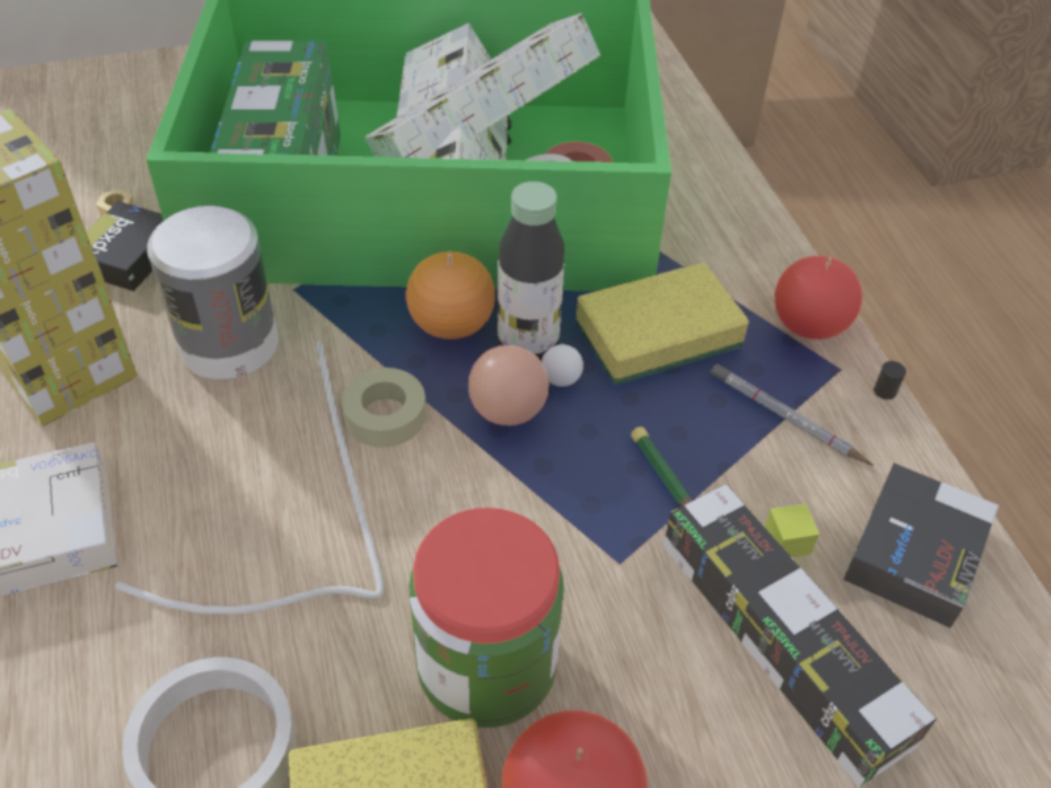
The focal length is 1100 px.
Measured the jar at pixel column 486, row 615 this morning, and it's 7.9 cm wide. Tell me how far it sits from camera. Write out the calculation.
Physical size ≈ 7.9 cm (given)
Endpoints: (411, 617), (560, 617)
Size in the image = 560 - 411 = 149 px
Depth = focal length · physical size / size in the image = 1100 · 7.9 / 149 = 58.3 cm
